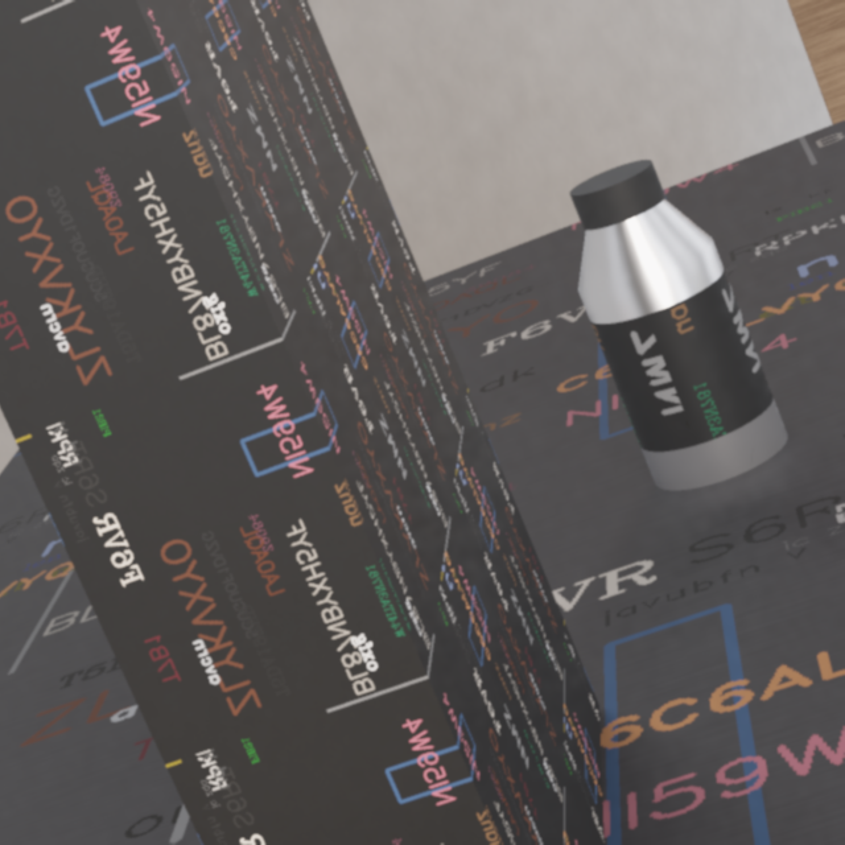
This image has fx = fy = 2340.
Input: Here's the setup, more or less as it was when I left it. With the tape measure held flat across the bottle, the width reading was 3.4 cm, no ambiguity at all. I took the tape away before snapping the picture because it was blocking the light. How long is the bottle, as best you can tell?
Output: Around 8 cm.
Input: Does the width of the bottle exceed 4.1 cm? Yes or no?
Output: No.
